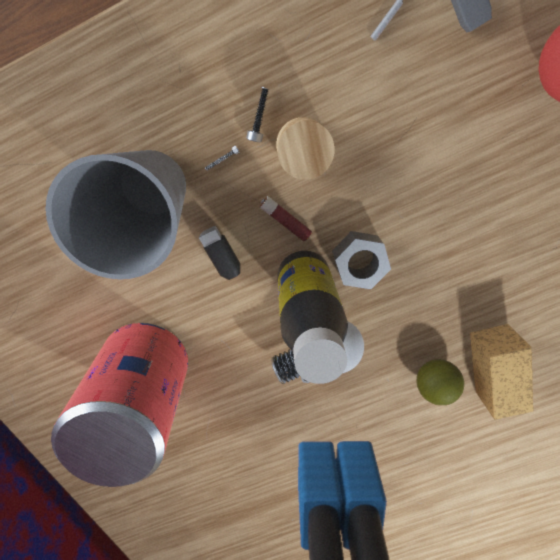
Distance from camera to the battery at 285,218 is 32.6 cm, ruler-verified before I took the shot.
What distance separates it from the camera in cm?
32.6 cm.

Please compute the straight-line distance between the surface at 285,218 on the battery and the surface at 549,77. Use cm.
18.8 cm.

